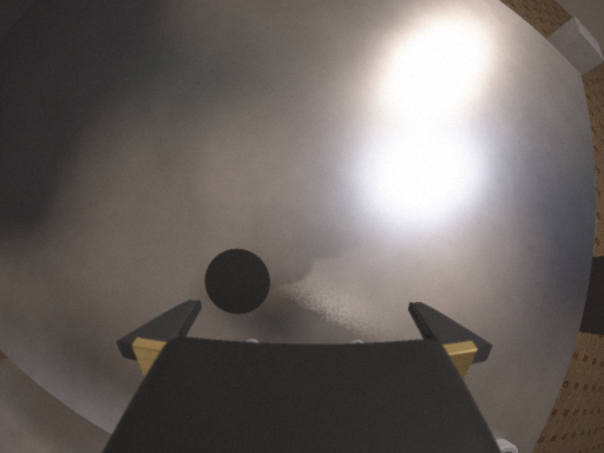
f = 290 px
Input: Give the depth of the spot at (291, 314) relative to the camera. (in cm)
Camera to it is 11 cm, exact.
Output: 11 cm
